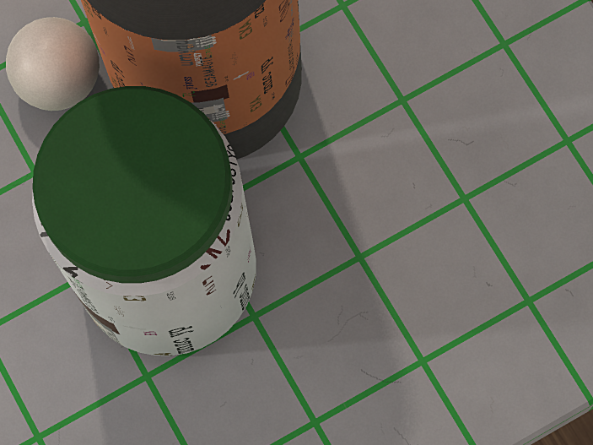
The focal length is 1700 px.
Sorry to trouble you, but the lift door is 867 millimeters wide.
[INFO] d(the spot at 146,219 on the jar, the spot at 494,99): 225 millimeters
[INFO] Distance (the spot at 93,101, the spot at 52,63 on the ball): 121 millimeters
